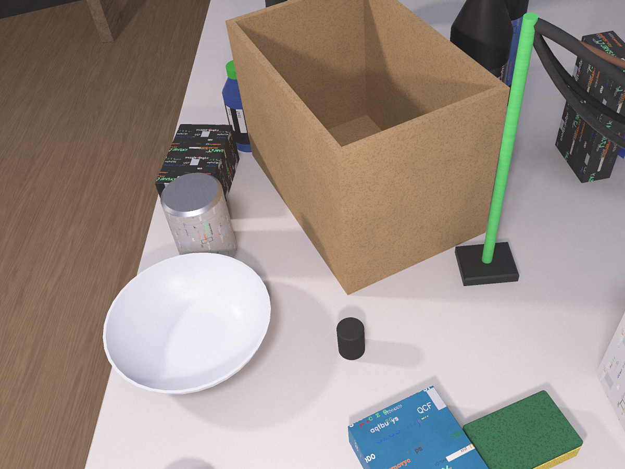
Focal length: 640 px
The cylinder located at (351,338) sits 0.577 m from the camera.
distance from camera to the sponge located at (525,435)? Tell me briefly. 0.514 m.
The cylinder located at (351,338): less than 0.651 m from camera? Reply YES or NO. YES
